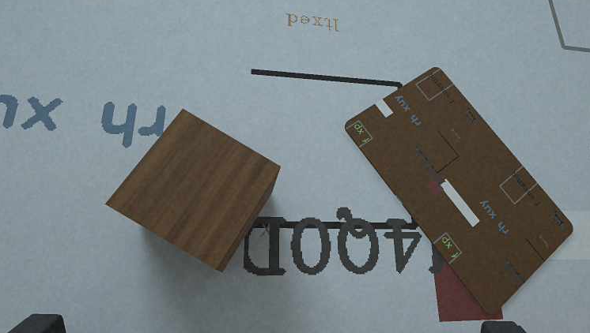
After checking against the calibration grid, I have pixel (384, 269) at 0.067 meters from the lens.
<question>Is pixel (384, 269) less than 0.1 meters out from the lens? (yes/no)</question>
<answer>yes</answer>
